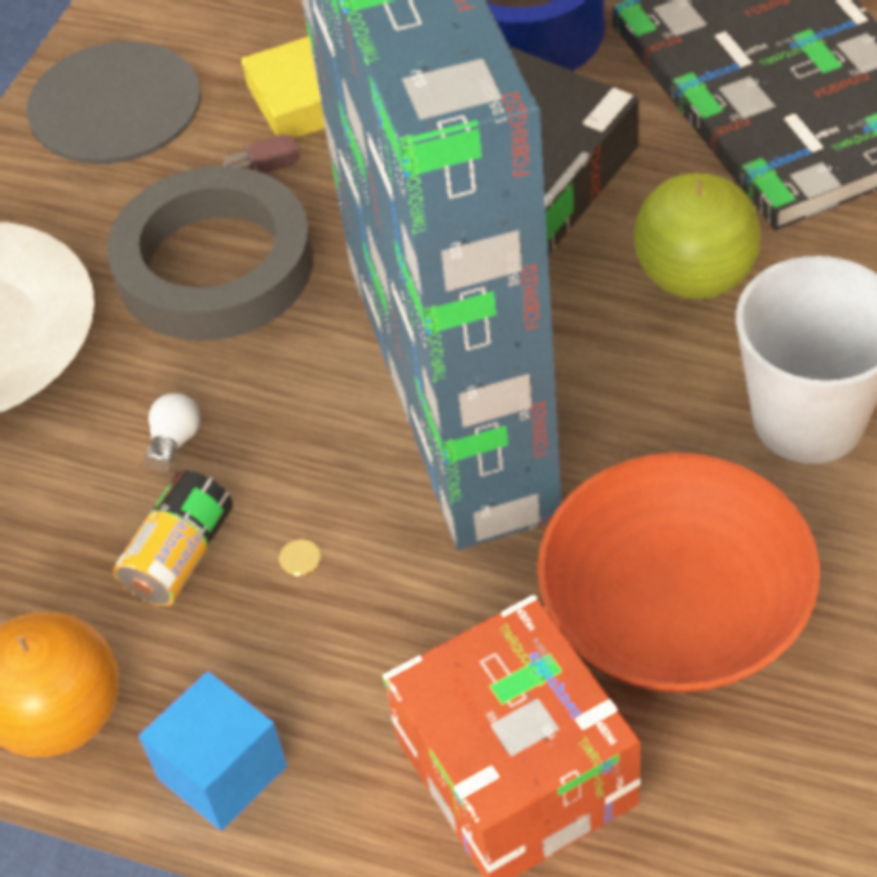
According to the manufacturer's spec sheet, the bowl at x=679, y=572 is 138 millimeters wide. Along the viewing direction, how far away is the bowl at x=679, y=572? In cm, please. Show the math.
Actual size: about 13.8 cm (as stated)
Opposite edges: (539, 572), (818, 572)
Apparent size = 818 - 539 = 279 px
Focal length: about 1840 px
Distance = focal length * actual size / apparent size = 1840 * 13.8 / 279 = 91.0 cm
